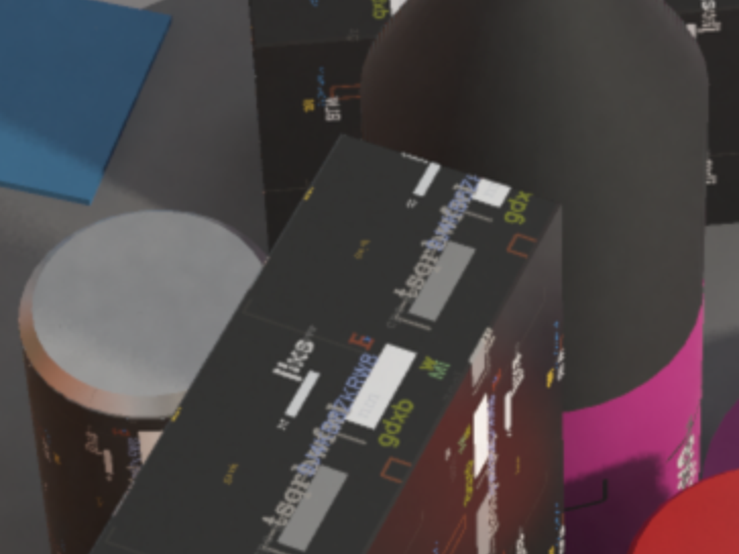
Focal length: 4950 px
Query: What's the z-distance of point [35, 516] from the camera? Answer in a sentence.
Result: It's about 145.8 centimetres away.
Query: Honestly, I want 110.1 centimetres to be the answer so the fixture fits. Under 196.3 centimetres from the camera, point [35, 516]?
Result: yep
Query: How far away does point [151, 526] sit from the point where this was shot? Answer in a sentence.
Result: The depth is 109.7 centimetres.
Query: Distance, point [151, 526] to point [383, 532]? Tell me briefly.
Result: Looks like 5.2 centimetres.
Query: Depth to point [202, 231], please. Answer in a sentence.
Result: Point [202, 231] sits about 138.2 centimetres away.
